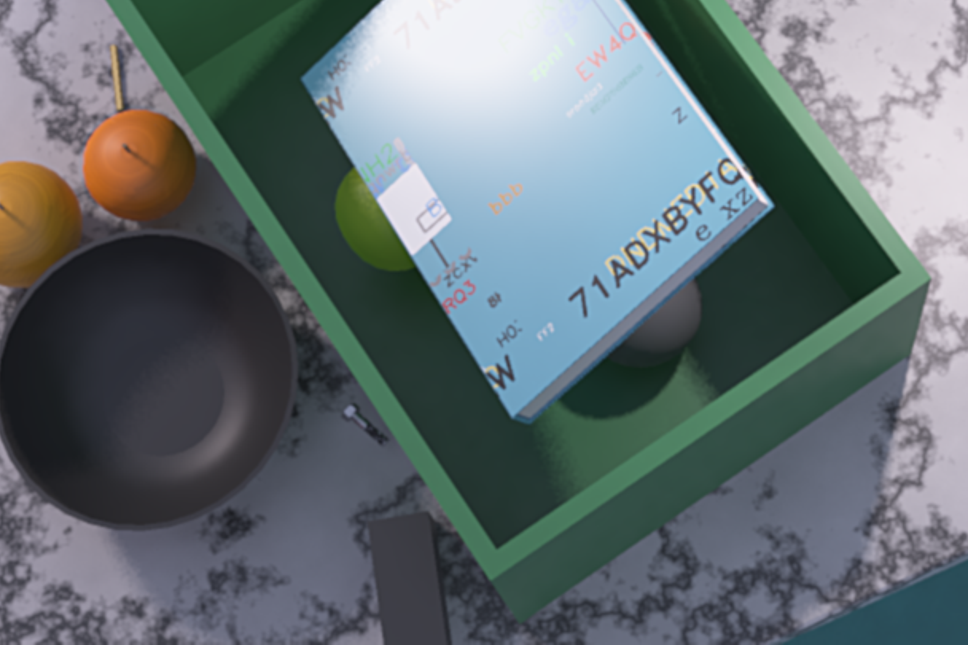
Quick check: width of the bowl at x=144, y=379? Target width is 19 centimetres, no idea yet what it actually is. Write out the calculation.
Distance from the camera ~ 143.1 cm
Endpoints: (36, 489), (255, 269)
Apparent size = sqrt((255 - 36)**2 + (489 - 269)**2) = 310 px
Focal length ~ 2660 px
Actual size = distance from the camera * apparent size / focal length = 143.1 * 310 / 2660 = 16.7 cm
